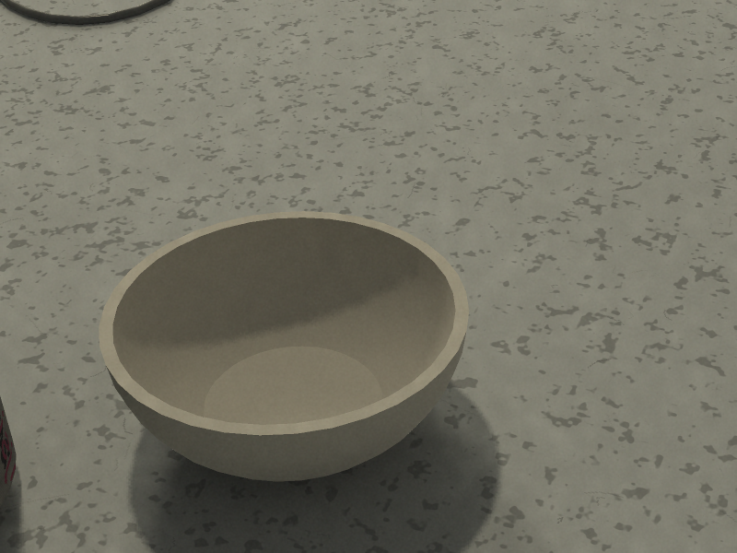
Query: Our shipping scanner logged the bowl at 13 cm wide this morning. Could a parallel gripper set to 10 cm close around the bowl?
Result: No
